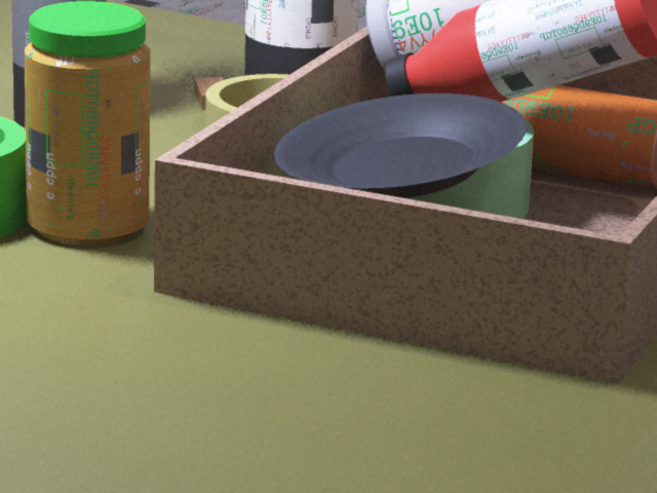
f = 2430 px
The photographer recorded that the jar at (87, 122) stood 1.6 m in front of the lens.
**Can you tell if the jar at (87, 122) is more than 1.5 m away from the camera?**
yes

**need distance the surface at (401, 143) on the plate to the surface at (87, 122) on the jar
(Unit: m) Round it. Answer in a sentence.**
The 3D distance between the surface at (401, 143) on the plate and the surface at (87, 122) on the jar comes to 0.2 m.

